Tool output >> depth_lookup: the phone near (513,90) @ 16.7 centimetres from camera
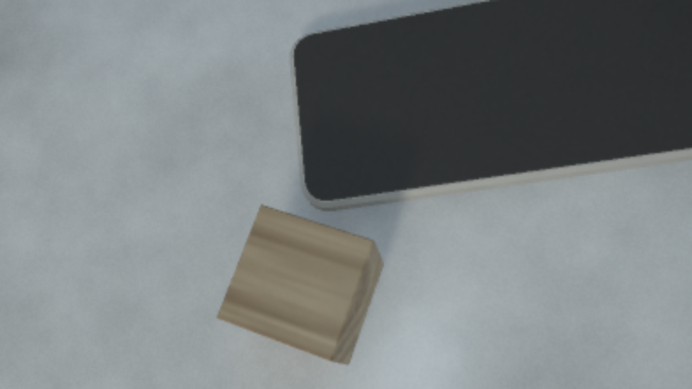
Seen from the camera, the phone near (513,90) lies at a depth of 16.7 centimetres.
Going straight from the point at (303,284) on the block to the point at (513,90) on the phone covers 8 centimetres.
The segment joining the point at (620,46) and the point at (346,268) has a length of 9.8 centimetres.
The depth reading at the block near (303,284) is 13.6 centimetres.
